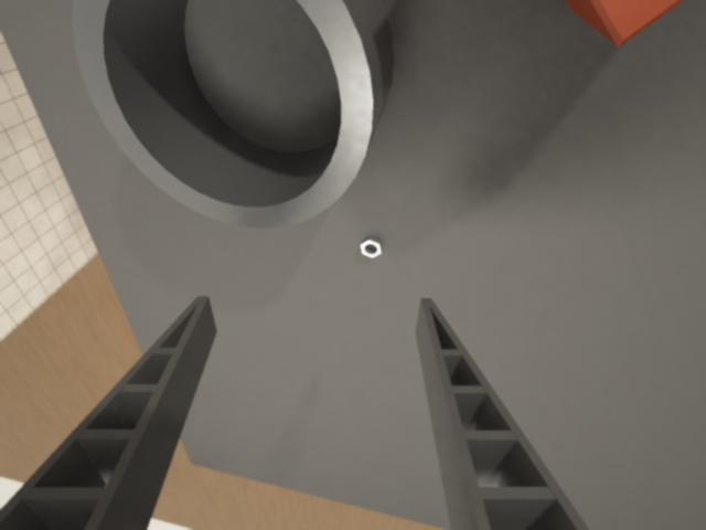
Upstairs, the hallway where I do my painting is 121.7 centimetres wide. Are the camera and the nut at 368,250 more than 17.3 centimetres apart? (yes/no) yes
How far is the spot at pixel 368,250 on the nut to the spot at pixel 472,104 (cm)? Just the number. 8.5
